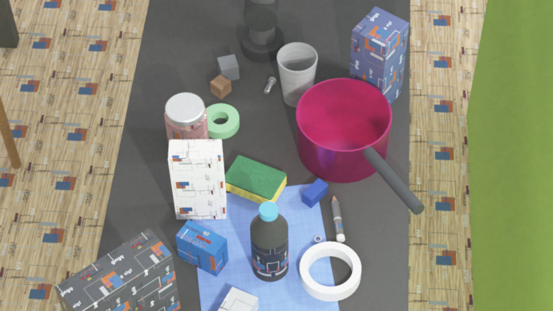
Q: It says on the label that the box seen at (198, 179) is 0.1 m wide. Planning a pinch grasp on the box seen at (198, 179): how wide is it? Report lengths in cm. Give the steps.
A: Actual size: about 10.0 cm, as given
Answer: 10.0 cm
